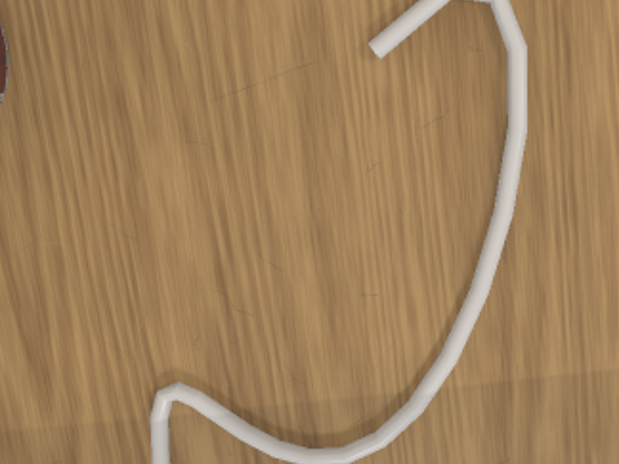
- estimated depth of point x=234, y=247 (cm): 22.1
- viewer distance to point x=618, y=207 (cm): 20.7
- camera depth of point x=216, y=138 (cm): 21.8
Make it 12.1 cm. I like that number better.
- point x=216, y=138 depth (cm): 21.8
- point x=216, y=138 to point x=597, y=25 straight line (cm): 10.5
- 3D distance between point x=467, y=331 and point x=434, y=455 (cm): 4
